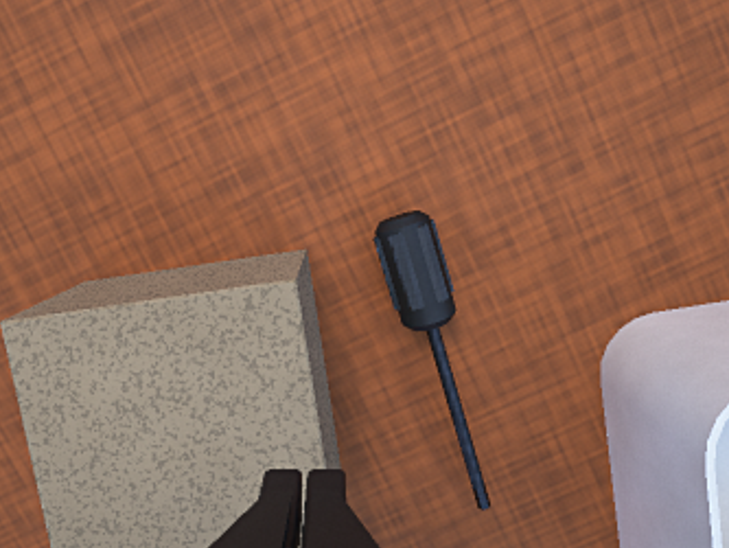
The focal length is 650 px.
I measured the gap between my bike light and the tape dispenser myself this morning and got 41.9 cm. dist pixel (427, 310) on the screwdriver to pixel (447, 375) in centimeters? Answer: 3.1 cm
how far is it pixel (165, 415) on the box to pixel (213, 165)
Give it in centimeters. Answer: 10.3 cm
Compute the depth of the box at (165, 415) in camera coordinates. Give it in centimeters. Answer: 20 cm
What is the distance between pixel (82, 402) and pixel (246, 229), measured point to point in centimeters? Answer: 9.3 cm
